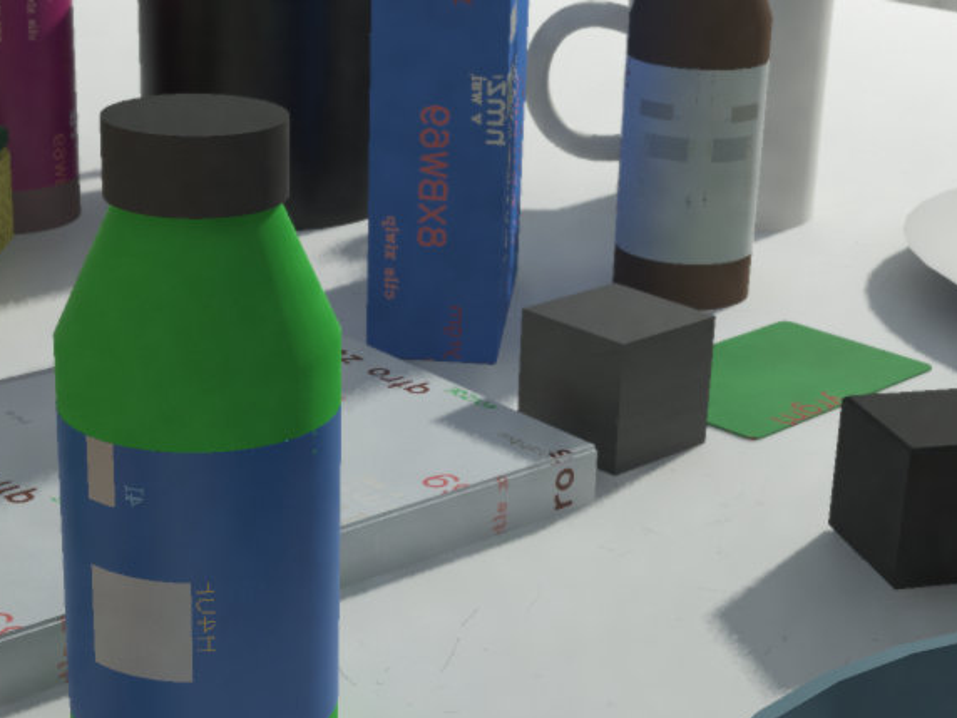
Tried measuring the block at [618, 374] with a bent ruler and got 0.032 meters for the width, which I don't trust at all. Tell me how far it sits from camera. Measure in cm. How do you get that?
Real size ≈ 4.9 cm
Edges: (519, 371), (709, 387)
Apparent size = sqrt((709 - 519)^2 + (387 - 371)^2) = 191 px
Focal length ≈ 1950 px
Distance from the camera = focal length * real size / apparent size = 1950 * 4.9 / 191 = 50.0 cm
